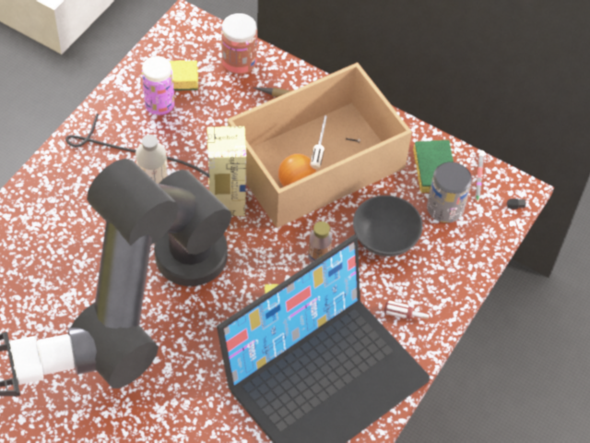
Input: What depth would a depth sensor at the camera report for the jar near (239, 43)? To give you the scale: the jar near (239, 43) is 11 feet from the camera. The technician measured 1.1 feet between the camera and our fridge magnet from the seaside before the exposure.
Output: 11 feet
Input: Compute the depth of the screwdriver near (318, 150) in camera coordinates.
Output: 10 feet
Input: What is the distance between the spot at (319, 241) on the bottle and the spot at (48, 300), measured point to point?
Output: 2 feet
